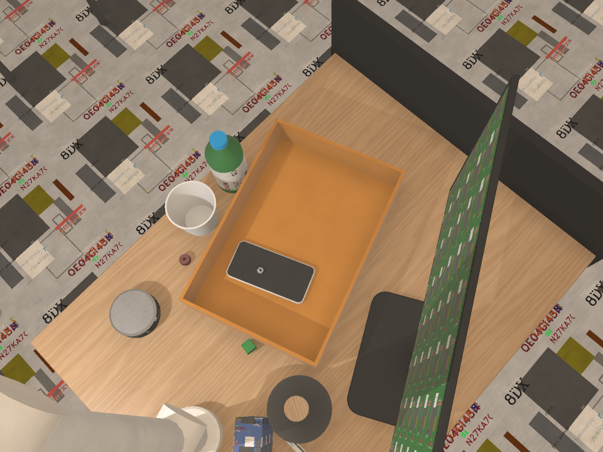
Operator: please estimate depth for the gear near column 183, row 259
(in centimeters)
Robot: 108.1
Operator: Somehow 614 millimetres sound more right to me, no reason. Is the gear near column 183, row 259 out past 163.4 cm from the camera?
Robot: no
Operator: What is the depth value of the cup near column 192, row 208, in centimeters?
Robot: 111.8
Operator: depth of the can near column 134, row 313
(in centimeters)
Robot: 102.9
